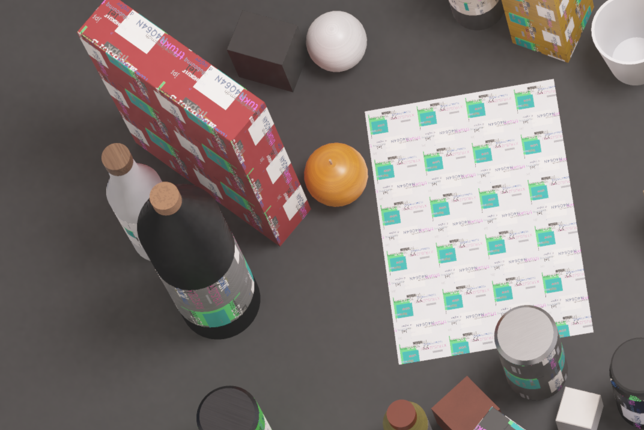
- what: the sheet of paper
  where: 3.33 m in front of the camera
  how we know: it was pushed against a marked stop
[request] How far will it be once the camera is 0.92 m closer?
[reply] 2.41 m.
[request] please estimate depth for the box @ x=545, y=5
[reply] 3.26 m.
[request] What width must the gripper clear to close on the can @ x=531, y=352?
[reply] 0.06 m.
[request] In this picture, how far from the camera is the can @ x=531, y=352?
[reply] 3.16 m.
